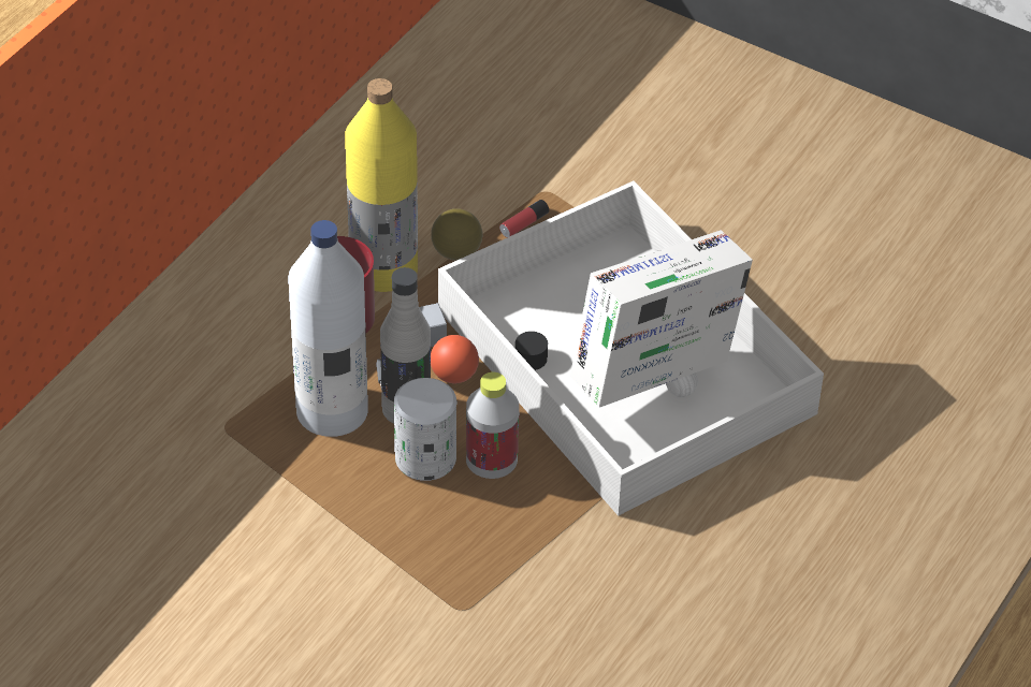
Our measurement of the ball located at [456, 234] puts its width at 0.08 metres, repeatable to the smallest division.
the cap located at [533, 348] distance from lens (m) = 4
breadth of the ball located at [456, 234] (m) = 0.08
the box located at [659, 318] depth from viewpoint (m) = 3.82
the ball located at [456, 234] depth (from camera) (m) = 4.12
